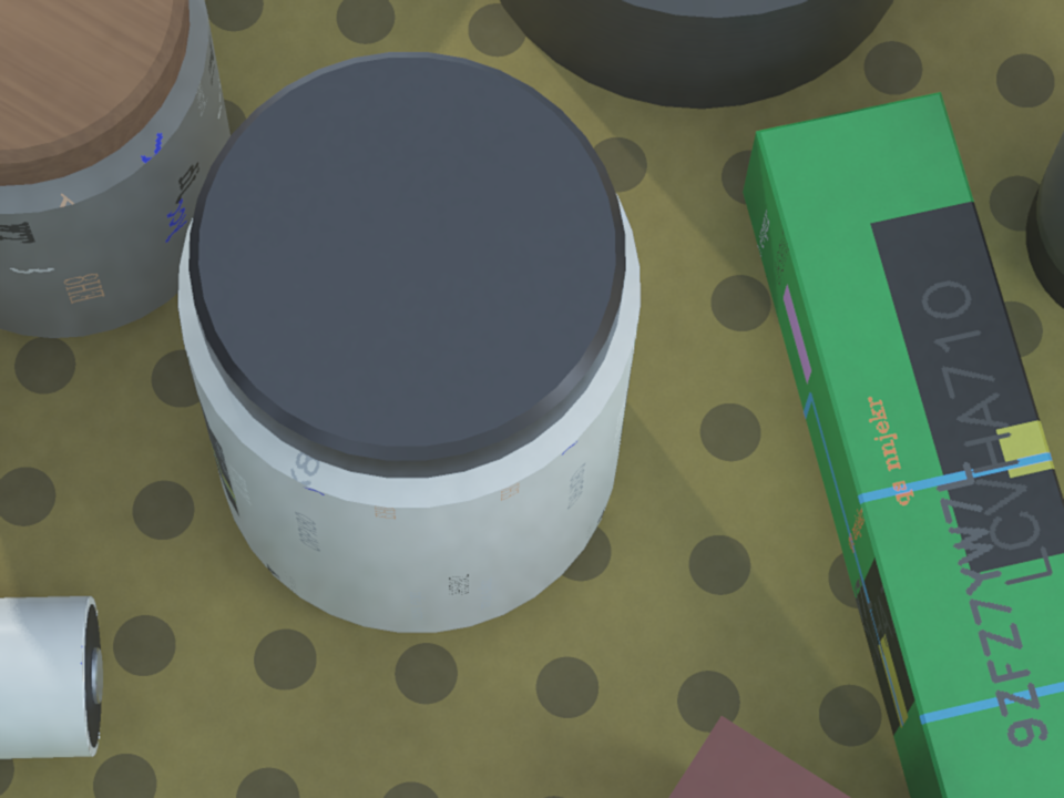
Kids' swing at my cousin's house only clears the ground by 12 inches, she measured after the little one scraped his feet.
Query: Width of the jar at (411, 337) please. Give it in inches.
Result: 3.3 inches
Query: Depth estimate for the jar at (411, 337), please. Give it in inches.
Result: 22 inches
